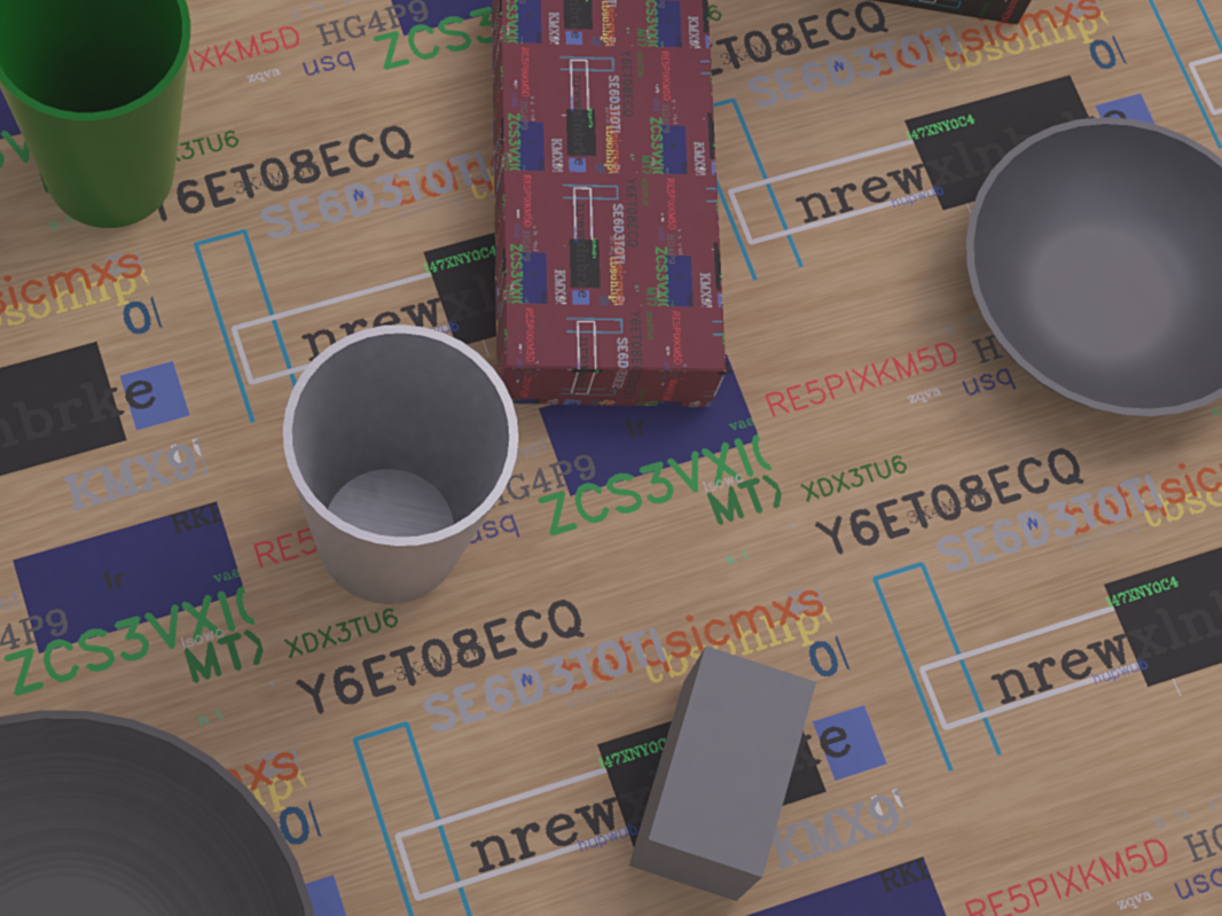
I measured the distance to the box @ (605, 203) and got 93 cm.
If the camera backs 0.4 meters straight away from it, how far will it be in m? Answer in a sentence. That would be 1.33 meters.
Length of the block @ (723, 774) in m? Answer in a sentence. The overall length of the block @ (723, 774) works out to 0.085 meters.
